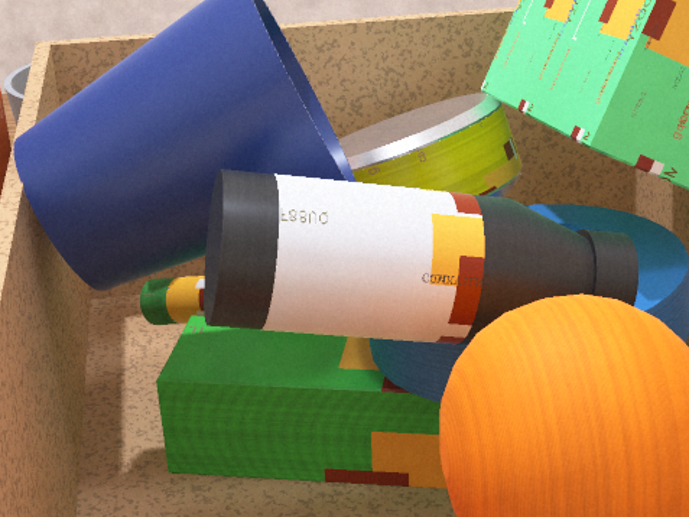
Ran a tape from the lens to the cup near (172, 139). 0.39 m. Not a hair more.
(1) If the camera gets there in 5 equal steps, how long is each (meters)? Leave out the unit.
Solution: 0.078
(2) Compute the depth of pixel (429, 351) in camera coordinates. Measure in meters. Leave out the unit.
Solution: 0.407
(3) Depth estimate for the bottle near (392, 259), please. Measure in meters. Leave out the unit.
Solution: 0.351
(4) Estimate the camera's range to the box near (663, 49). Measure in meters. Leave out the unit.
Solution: 0.395
